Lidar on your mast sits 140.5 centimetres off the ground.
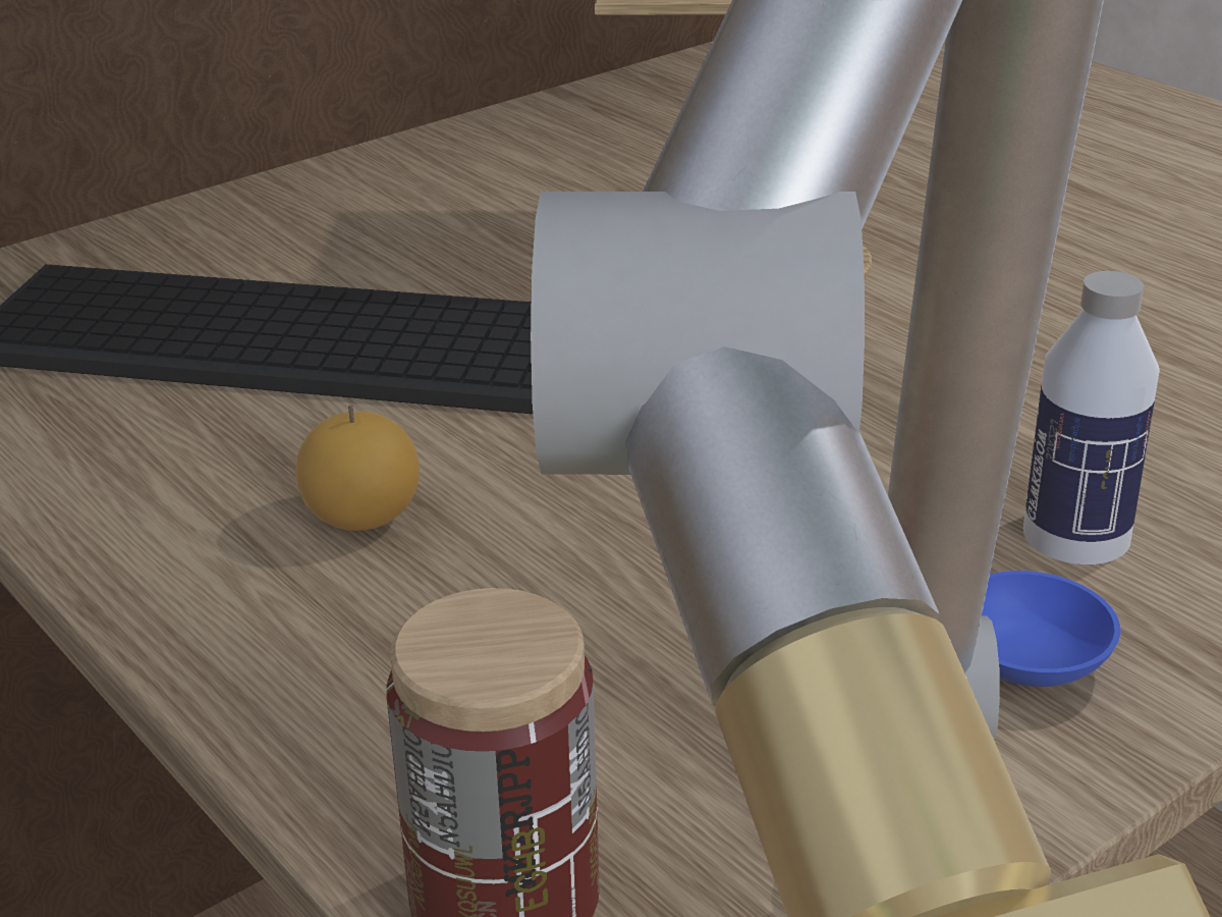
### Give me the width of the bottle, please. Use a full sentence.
The bottle measures 5.8 centimetres across.

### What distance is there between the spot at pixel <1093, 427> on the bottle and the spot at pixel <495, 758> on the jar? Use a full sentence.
The segment joining the spot at pixel <1093, 427> on the bottle and the spot at pixel <495, 758> on the jar has a length of 41 centimetres.

